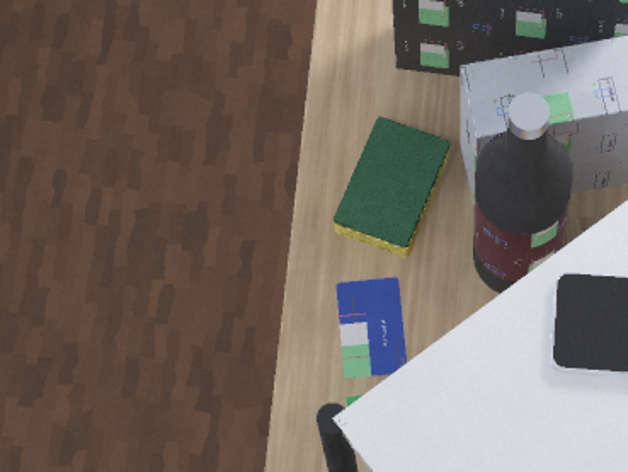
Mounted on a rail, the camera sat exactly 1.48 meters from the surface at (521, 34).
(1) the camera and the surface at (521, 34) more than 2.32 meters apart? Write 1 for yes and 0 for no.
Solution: 0
